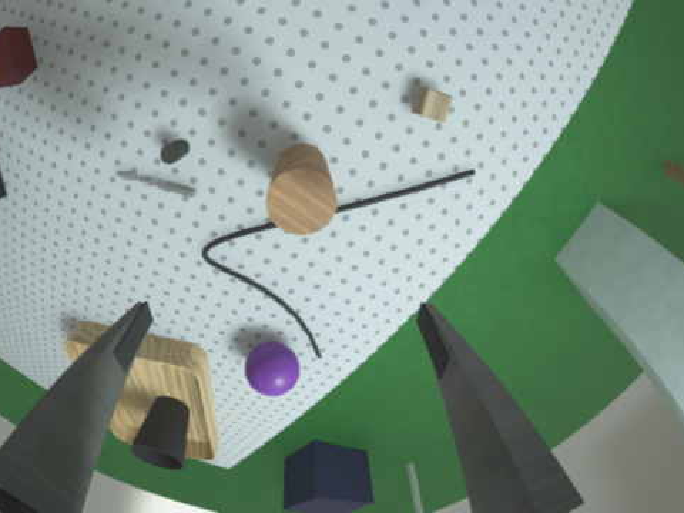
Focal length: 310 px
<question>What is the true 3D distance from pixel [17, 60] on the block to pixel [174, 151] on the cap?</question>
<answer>17.9 cm</answer>
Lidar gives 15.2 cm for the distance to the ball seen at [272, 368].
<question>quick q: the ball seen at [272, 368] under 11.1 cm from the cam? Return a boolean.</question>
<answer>false</answer>
